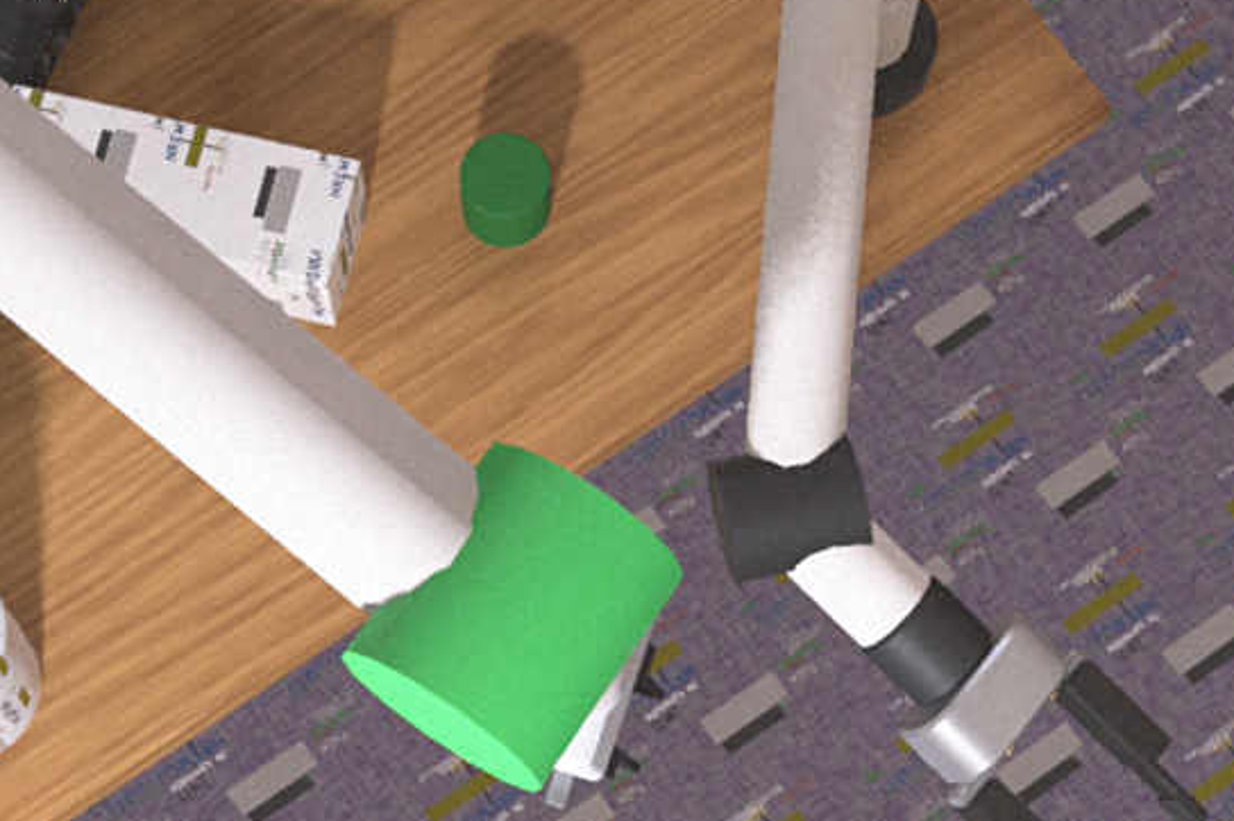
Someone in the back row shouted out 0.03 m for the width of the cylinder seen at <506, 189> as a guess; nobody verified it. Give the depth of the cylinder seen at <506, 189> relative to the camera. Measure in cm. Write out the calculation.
Physical size ≈ 4.8 cm
Edge pixels: (461, 189), (550, 189)
Size in pixels = 550 - 461 = 89 px
Focal length ≈ 3360 px
Depth = focal length * physical size / size in pixels = 3360 * 4.8 / 89 = 181.2 cm
